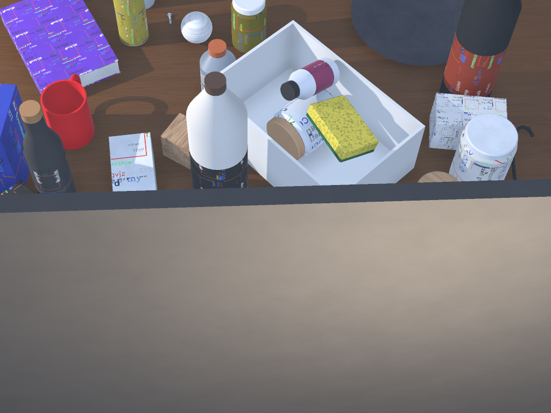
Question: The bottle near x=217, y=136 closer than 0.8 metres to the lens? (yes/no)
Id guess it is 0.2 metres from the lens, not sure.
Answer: no

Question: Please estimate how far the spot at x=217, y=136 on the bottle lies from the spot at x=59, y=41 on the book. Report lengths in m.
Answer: 0.5 metres

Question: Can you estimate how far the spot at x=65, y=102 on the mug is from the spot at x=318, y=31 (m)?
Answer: 0.5 metres

